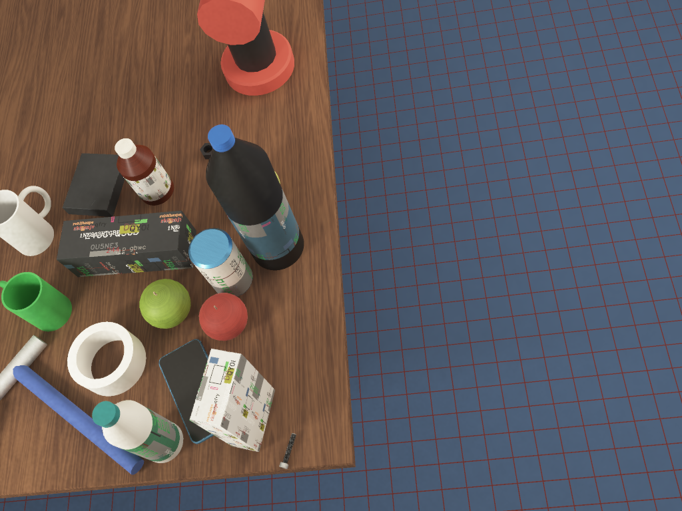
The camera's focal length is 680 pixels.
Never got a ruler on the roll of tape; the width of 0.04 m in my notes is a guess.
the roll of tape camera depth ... 1.06 m
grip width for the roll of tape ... 0.11 m
